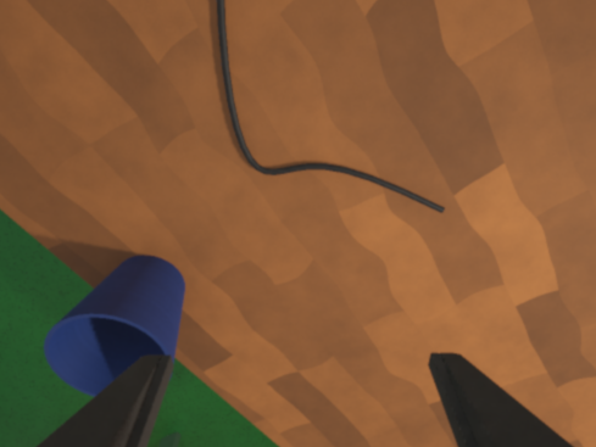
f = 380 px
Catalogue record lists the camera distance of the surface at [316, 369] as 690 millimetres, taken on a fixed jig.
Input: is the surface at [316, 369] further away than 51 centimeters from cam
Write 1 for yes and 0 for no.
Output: 1
